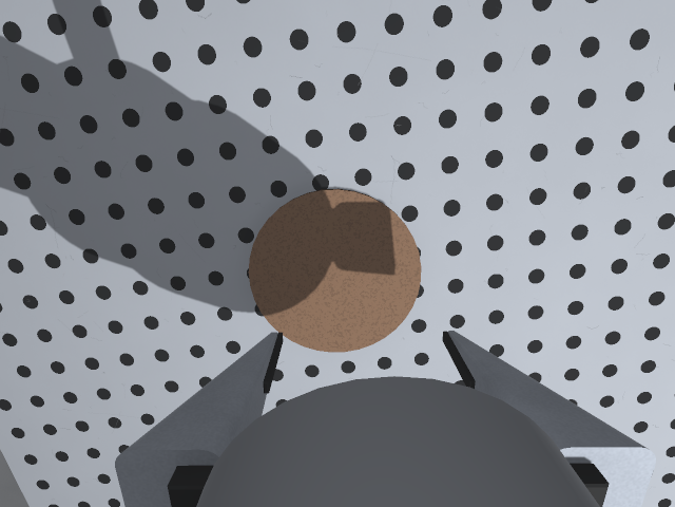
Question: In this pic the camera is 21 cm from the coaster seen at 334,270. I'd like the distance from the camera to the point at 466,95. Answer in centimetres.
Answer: About 19 cm

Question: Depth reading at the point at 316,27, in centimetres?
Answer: About 18 cm

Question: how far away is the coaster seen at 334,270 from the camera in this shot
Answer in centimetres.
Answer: 21 cm

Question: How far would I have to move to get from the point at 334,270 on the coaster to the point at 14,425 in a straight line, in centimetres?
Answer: About 25 cm

